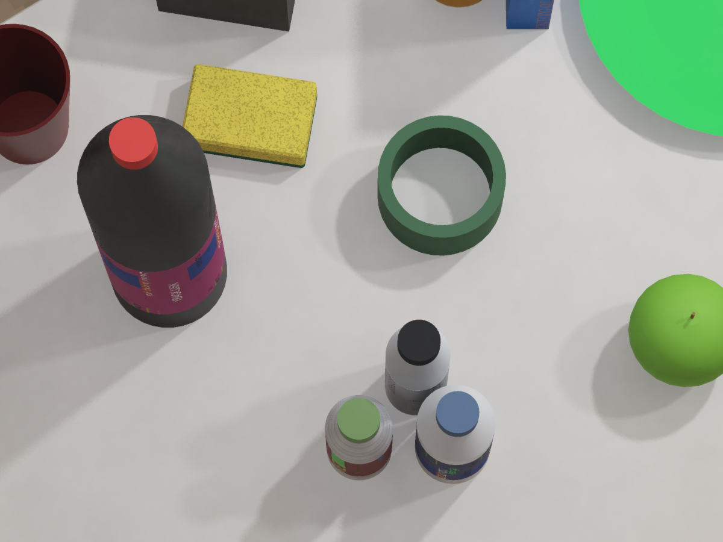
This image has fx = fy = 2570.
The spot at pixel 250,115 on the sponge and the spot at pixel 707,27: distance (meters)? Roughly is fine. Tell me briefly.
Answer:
Close to 0.4 metres.
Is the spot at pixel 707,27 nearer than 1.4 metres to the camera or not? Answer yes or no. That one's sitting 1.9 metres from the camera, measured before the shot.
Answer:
no
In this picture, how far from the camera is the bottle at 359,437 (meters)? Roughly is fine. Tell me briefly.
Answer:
1.7 metres from the camera.
